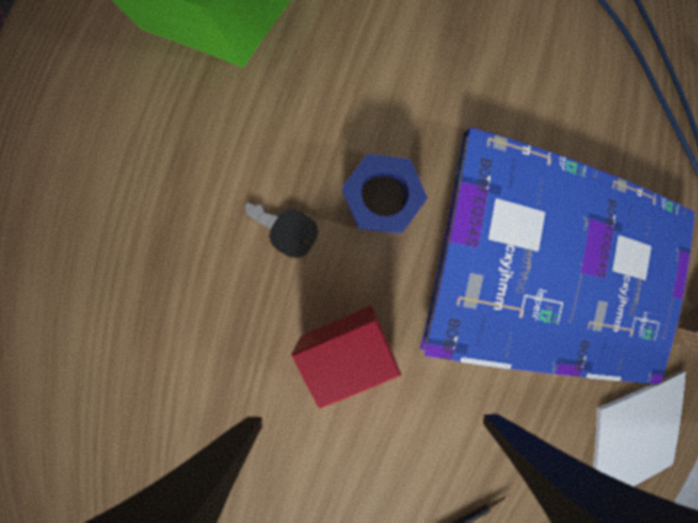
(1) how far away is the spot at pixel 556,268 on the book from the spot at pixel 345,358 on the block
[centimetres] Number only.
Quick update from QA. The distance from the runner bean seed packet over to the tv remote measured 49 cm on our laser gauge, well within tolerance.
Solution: 13
